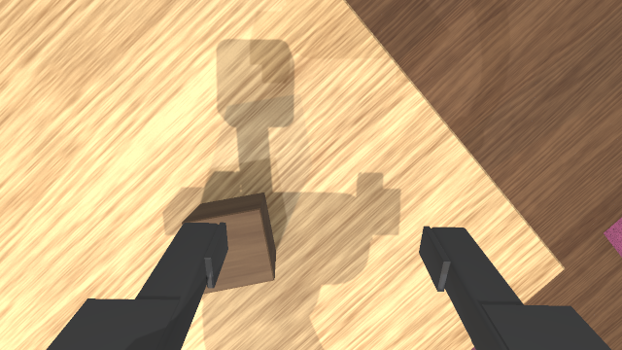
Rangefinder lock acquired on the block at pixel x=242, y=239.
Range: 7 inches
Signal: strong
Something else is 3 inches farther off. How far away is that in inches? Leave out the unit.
10

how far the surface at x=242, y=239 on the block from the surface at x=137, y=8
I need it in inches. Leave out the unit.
5.6

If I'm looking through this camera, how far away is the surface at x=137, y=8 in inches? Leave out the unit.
7.6

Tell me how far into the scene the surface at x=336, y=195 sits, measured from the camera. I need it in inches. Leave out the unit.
8.7

